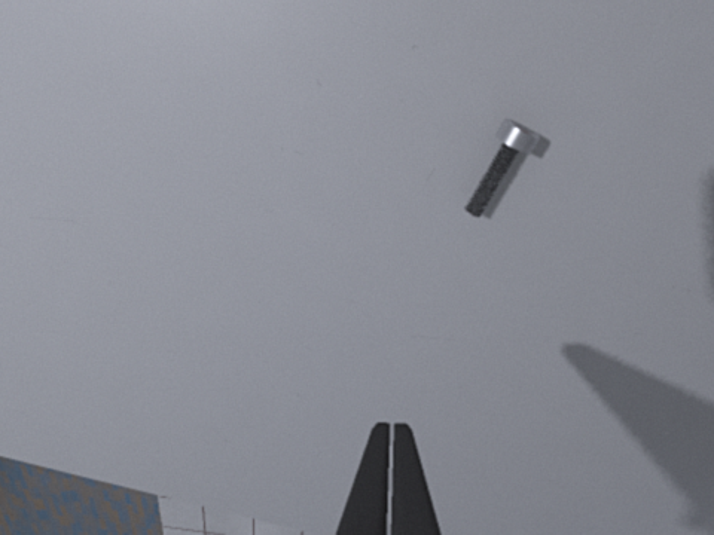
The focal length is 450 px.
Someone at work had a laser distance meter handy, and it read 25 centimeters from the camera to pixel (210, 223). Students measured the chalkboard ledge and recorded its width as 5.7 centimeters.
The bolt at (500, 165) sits 20.3 centimeters from the camera.
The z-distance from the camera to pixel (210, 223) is 25 centimeters.
